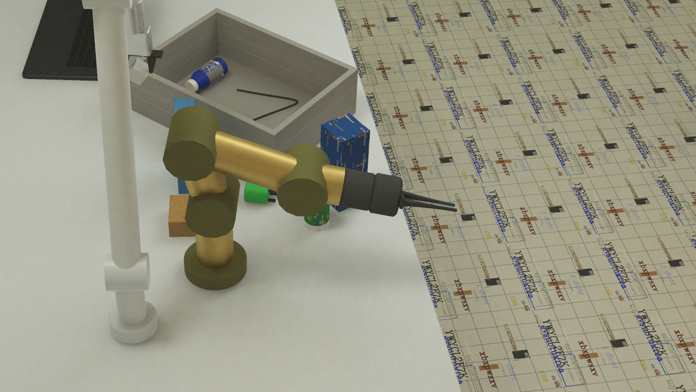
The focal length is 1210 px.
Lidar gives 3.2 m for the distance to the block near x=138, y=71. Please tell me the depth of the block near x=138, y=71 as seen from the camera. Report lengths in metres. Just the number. 3.2
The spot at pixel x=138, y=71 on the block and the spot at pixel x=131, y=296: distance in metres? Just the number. 0.66
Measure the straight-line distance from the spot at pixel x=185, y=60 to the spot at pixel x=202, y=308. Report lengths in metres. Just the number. 1.02
